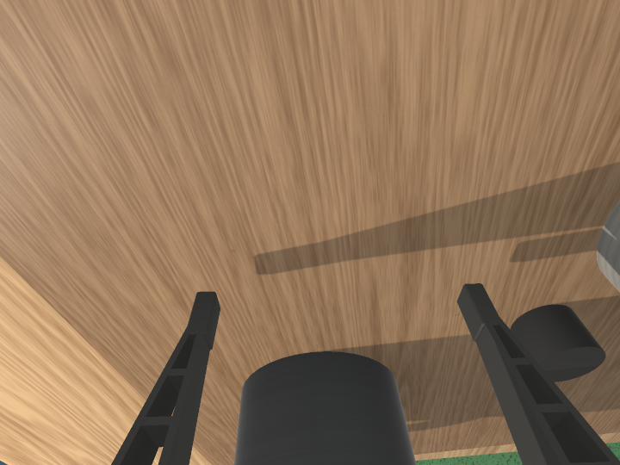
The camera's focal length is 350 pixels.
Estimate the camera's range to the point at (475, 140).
9.6 cm
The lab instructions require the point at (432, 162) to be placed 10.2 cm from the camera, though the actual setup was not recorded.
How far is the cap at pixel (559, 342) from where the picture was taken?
13.2 cm
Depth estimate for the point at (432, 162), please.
9.9 cm
